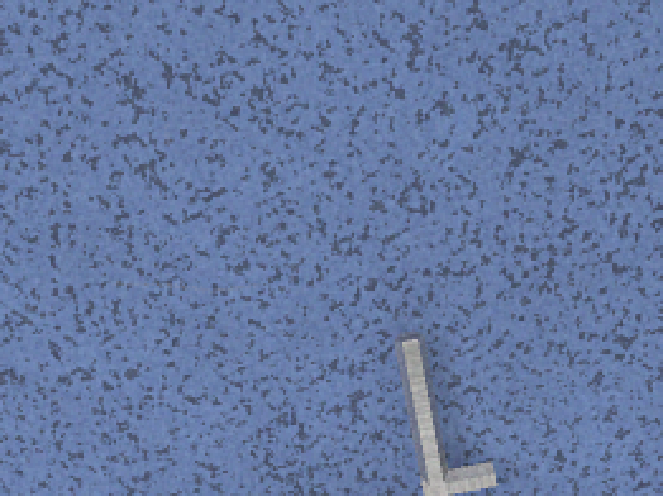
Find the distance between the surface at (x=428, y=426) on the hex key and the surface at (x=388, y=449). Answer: It's about 0.013m.
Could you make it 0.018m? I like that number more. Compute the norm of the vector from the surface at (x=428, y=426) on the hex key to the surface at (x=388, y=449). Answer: roughly 0.013m
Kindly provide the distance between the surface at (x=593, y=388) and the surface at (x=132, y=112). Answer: The distance is about 0.108m.
